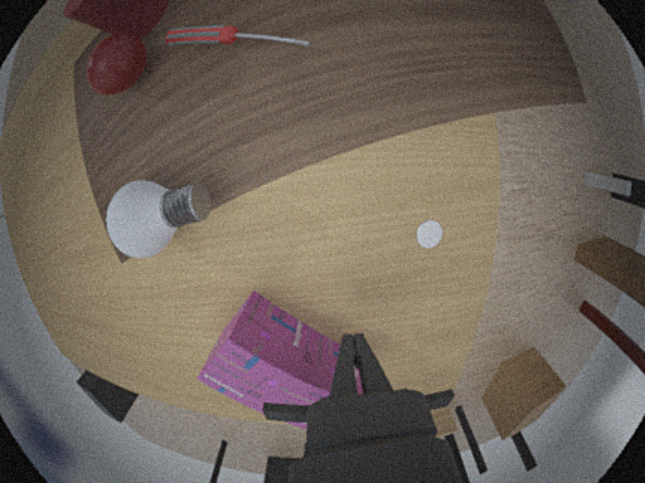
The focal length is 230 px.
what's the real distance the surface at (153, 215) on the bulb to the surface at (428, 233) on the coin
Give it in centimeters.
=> ~19.4 cm
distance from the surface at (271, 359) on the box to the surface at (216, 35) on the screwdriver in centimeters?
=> ~23 cm
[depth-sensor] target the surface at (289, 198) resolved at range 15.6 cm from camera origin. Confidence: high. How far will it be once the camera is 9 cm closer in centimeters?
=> 6.6 cm
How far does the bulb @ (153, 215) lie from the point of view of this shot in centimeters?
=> ~11.5 cm
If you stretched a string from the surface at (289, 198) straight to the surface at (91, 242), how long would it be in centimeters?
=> ~25.5 cm
